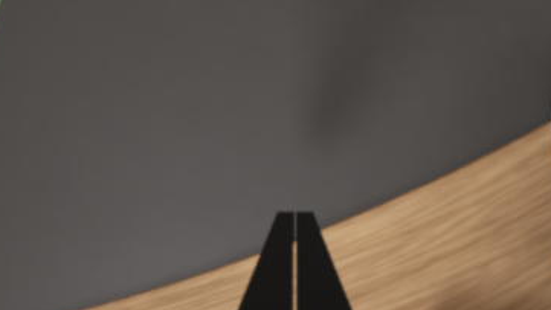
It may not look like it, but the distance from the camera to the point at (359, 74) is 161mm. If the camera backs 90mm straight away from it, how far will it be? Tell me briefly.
Going by the figure you gave, it's 251mm.
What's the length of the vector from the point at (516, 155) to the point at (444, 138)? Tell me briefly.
44mm
